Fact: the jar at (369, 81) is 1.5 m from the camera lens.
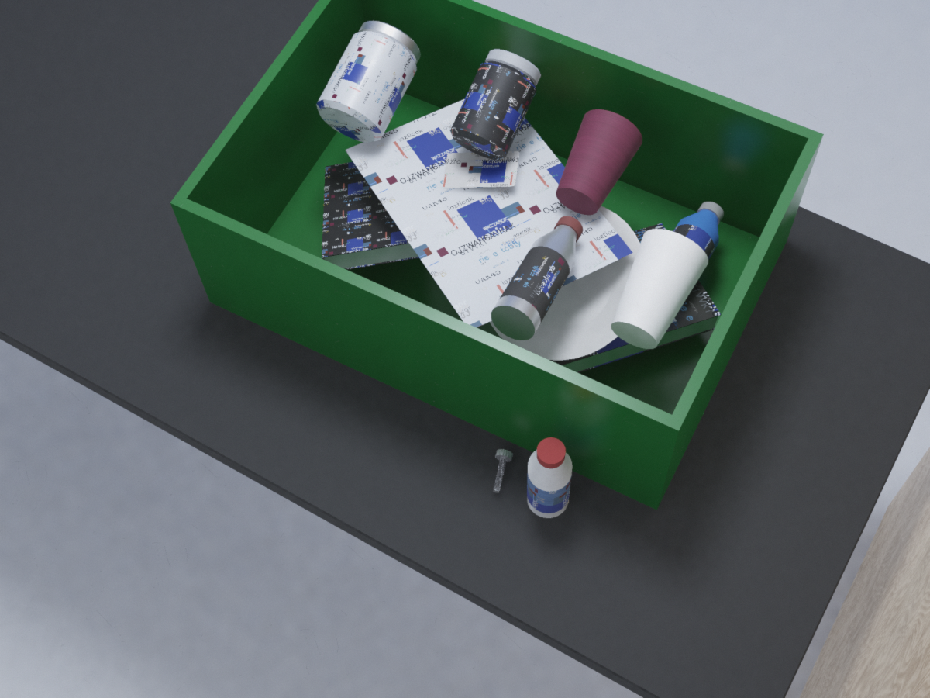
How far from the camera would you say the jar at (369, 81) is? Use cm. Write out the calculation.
Depth = 150.0 cm (given)
Answer: 150.0 cm
